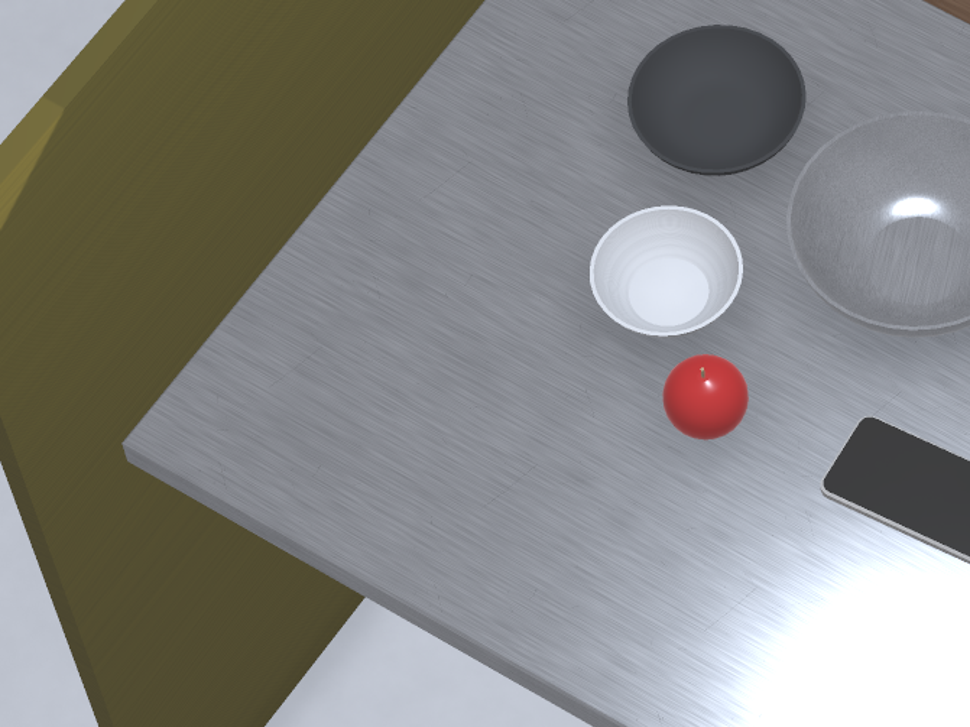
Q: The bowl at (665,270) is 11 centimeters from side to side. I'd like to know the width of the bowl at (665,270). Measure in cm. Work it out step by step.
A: Actual span ≈ 11.0 cm (your figure)
Answer: 11.0 cm
